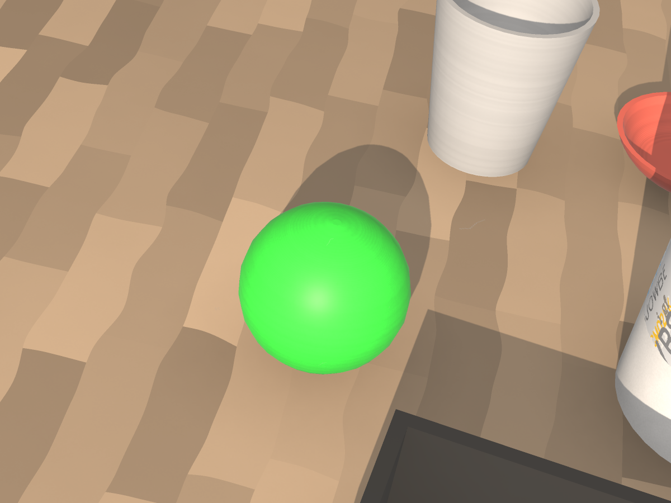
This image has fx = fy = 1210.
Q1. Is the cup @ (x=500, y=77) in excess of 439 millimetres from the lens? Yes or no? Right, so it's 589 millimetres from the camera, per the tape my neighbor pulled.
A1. Yes

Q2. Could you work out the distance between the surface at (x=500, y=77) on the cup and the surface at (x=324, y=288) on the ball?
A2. Approximately 177 millimetres

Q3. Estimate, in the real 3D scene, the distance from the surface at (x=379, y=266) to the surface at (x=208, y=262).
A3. Approximately 112 millimetres

